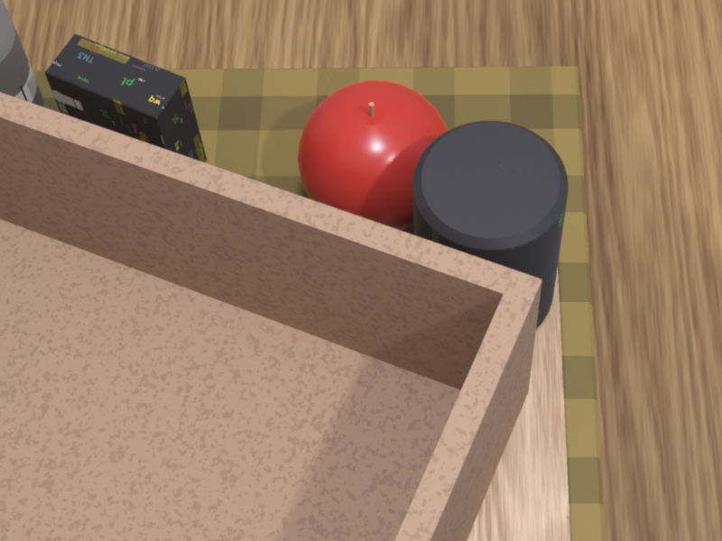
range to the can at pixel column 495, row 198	66 cm.
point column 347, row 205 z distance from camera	73.3 cm.
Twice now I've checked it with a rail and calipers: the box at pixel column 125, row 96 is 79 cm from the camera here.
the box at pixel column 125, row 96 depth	79 cm.
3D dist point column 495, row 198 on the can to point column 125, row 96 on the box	22.6 cm.
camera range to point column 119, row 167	72.2 cm.
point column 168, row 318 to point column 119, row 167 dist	12 cm.
